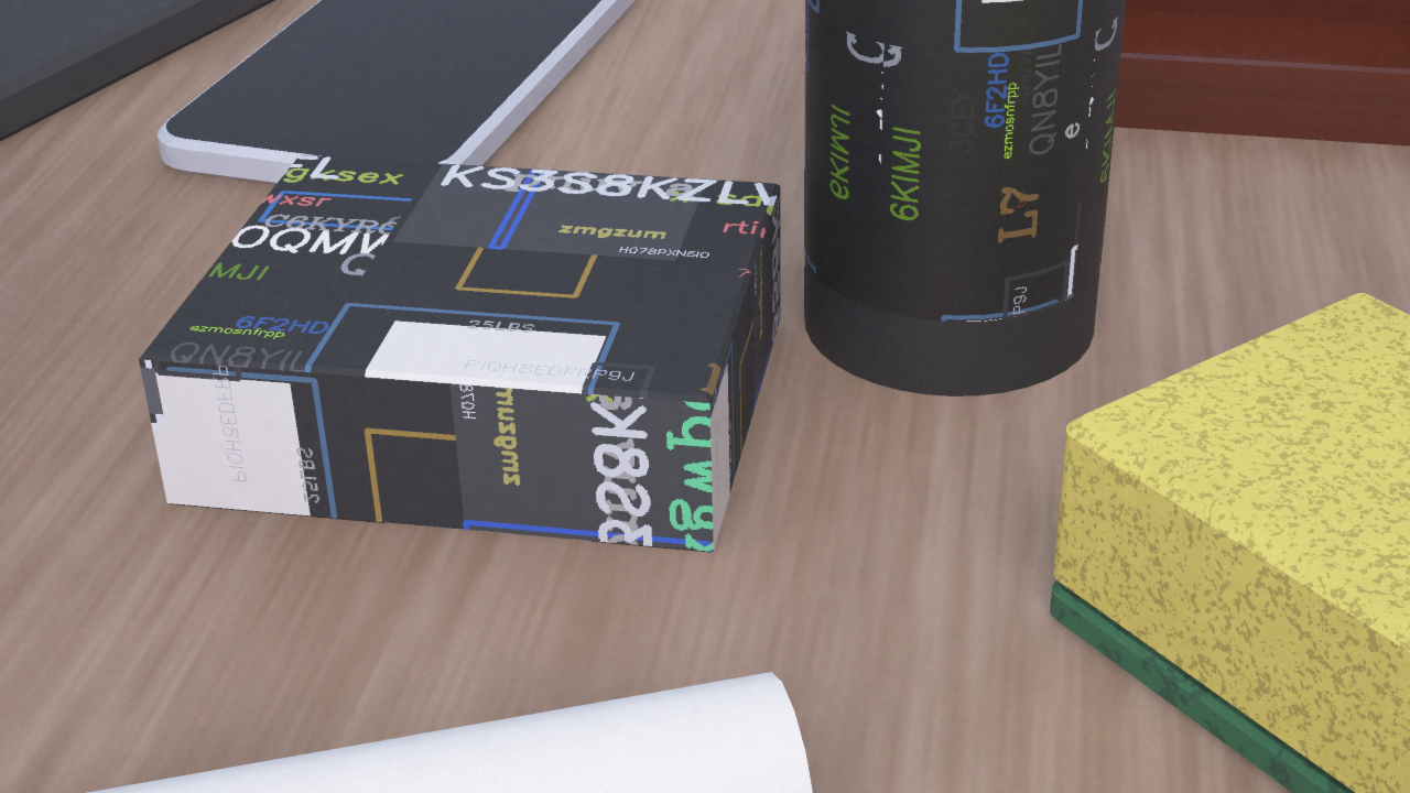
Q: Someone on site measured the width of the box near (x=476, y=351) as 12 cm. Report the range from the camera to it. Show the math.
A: Real size = 12.0 cm (from the question)
Edges: (160, 331), (764, 369)
Apparent size = √((764 - 160)² + (369 - 331)²) = 605 px
Focal length ≈ 2030 px
Distance = focal length · real size / apparent size = 2030 · 12.0 / 605 = 40.3 cm
